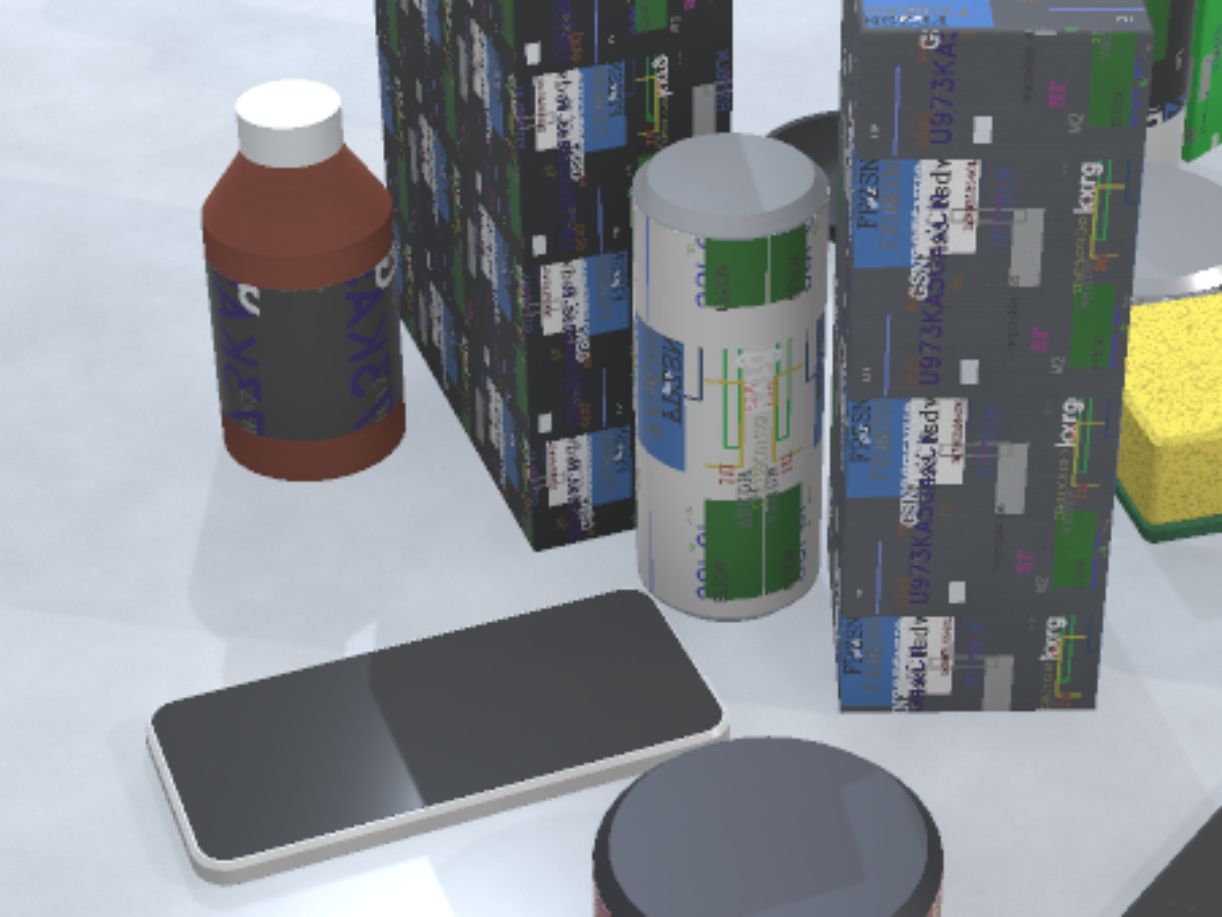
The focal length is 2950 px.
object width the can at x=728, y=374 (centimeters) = 5.1
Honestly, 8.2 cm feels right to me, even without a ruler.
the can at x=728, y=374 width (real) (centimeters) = 5.1
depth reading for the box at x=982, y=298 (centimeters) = 74
